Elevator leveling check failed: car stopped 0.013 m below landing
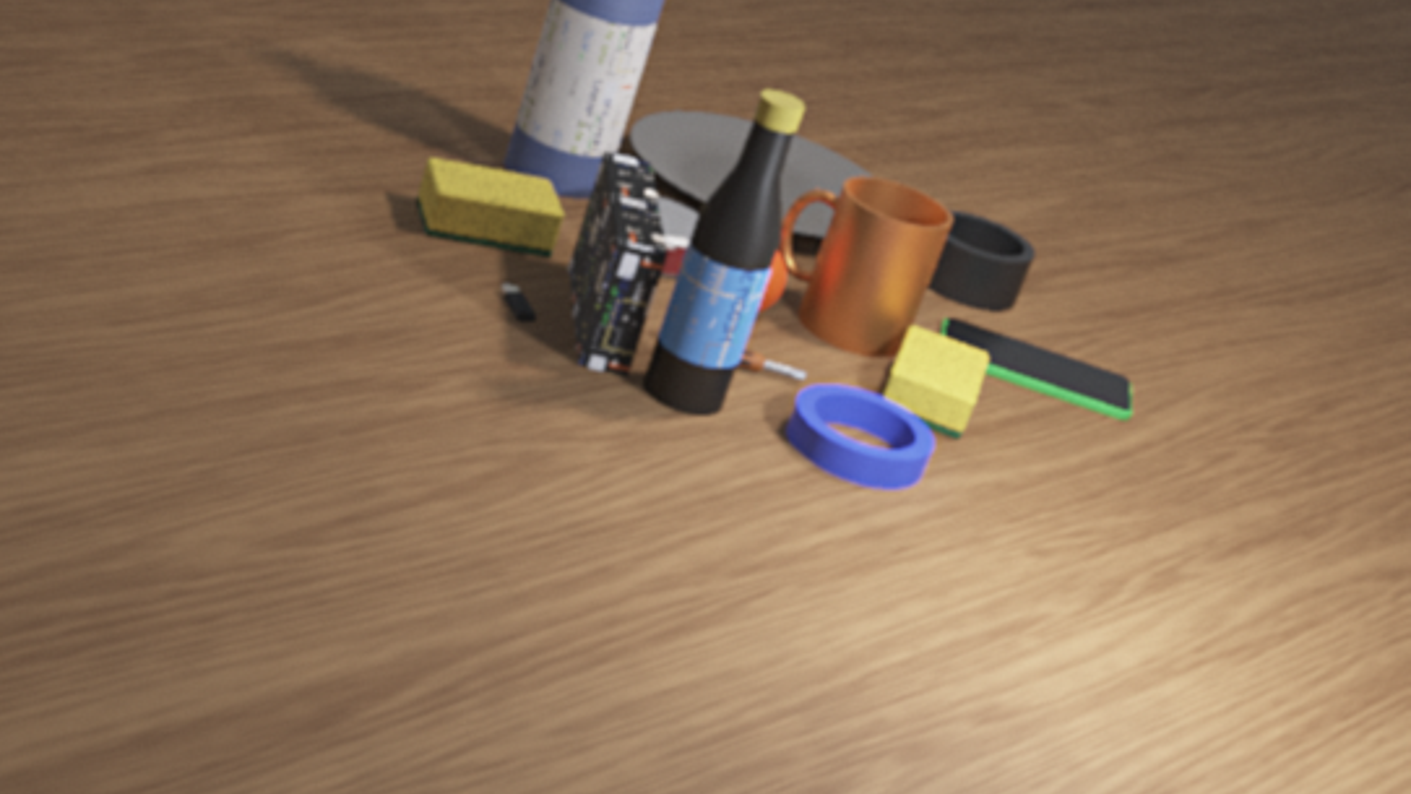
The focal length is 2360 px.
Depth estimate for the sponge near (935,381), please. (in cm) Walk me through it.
Real size ≈ 6.2 cm
Edges: (893, 367), (974, 397)
Size in pixels = √((974 − 893)² + (397 − 367)²) = 86 px
Depth = focal length × real size ÷ size in pixels = 2360 × 6.2 ÷ 86 = 170.1 cm
